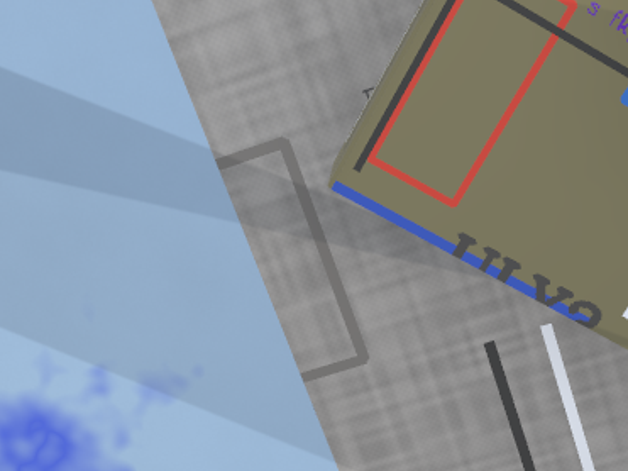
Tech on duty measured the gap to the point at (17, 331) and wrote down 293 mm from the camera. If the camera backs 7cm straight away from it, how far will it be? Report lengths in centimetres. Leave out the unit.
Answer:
36.3
